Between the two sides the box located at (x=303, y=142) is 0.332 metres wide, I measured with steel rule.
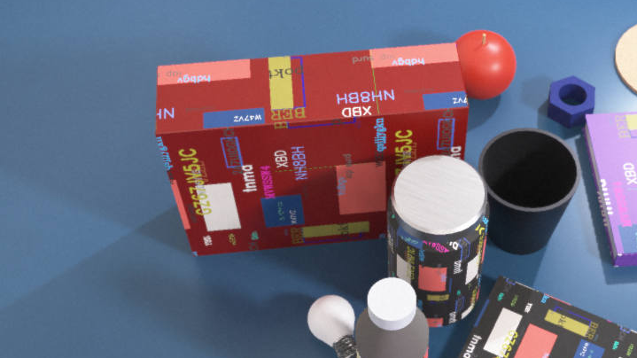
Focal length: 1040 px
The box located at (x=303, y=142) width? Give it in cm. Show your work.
Physical size = 33.2 cm (given)
No estimate is needed, so the answer is 33.2 cm.
